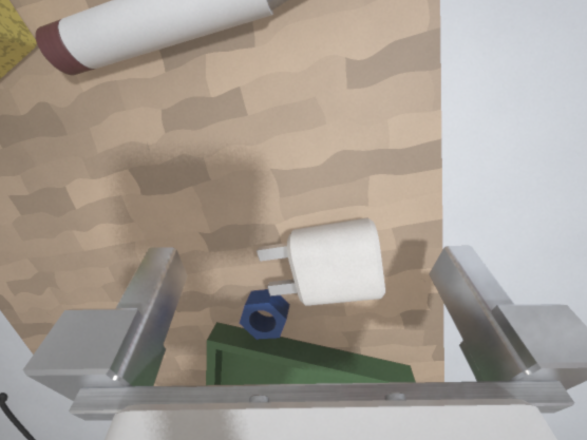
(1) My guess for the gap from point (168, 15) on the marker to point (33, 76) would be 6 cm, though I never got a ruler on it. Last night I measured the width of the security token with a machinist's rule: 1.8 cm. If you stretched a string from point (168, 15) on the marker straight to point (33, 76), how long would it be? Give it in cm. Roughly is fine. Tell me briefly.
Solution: About 9 cm, straight-line.
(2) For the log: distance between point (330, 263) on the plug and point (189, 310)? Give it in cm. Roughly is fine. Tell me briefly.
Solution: Around 11 cm, point to point.
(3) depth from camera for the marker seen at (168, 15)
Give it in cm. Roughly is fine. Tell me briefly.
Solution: Approximately 10 cm.
